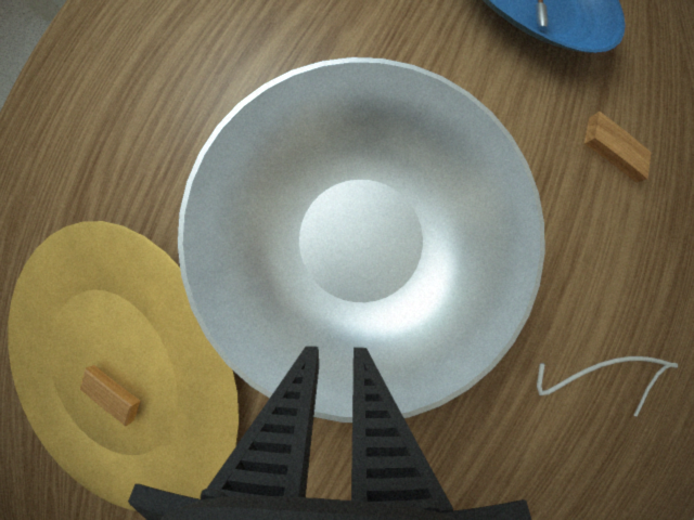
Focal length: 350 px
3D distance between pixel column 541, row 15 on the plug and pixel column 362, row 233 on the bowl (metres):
0.24
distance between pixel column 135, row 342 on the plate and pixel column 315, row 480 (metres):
0.16
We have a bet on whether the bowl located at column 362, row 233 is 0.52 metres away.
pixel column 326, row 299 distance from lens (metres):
0.21
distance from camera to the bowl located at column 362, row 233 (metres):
0.21
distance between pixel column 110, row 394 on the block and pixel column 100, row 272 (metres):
0.09
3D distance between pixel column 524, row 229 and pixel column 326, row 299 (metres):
0.12
